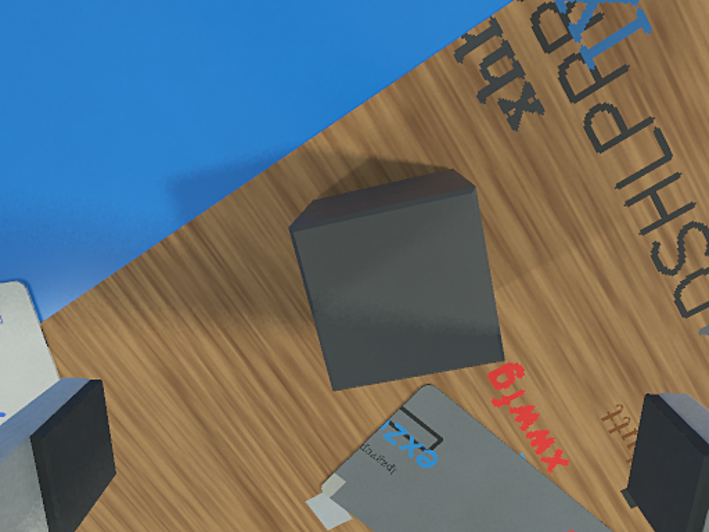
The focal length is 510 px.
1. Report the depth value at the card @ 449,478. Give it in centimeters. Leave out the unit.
16.6
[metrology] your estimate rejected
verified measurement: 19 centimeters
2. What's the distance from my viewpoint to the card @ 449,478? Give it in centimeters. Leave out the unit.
19
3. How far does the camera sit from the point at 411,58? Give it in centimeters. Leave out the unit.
15.2
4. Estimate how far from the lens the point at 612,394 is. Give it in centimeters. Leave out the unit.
17.7
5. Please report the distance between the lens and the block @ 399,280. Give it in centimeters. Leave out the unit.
12.4
